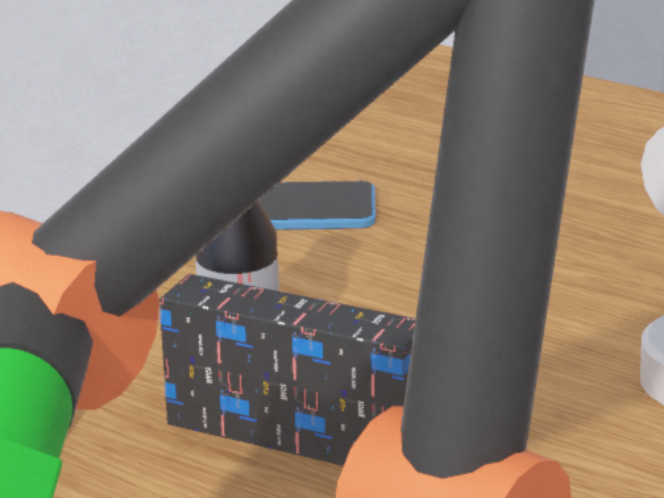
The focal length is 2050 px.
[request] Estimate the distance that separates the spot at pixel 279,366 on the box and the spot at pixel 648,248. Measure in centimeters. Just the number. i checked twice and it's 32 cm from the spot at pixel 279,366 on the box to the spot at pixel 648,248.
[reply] 32
